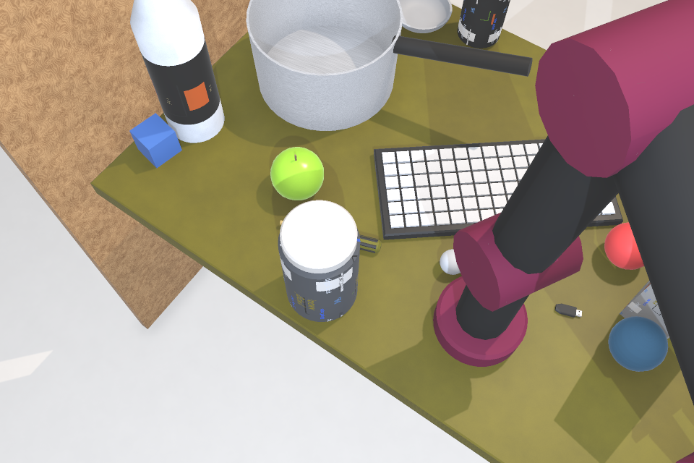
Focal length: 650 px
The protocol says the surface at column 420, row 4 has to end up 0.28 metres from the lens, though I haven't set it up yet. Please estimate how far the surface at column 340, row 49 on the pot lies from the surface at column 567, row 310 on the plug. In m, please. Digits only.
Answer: 0.486
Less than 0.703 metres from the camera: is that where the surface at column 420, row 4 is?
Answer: No.
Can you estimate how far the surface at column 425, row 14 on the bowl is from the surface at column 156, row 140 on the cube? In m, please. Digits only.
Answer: 0.448
